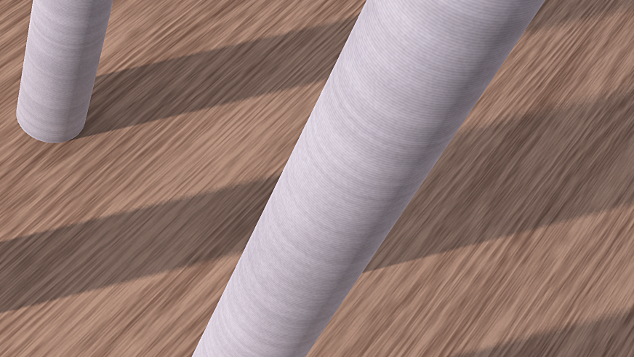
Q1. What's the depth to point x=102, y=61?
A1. I'd say 44.7 centimetres.

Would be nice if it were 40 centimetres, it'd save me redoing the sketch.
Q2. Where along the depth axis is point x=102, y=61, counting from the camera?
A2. It's roughly 44.7 centimetres from the lens.

